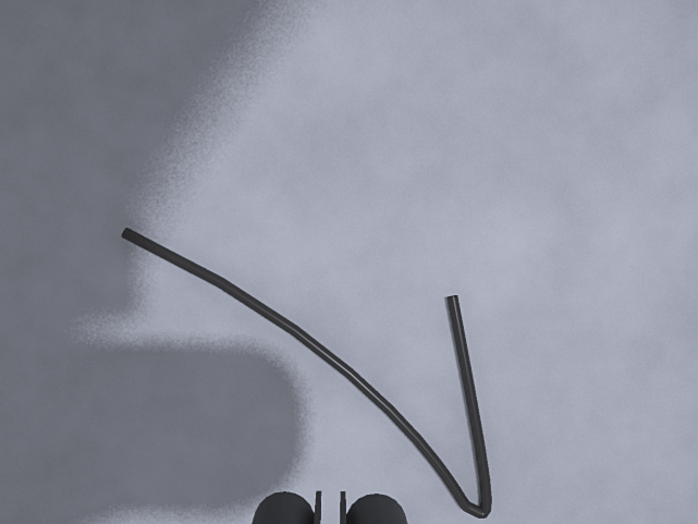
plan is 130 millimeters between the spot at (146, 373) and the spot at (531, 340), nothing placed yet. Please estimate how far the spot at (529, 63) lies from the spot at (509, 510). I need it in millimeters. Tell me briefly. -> approx 209 millimeters
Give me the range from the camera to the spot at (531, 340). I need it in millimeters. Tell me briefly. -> About 297 millimeters from the camera.
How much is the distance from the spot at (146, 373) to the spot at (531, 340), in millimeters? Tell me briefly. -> Close to 181 millimeters.
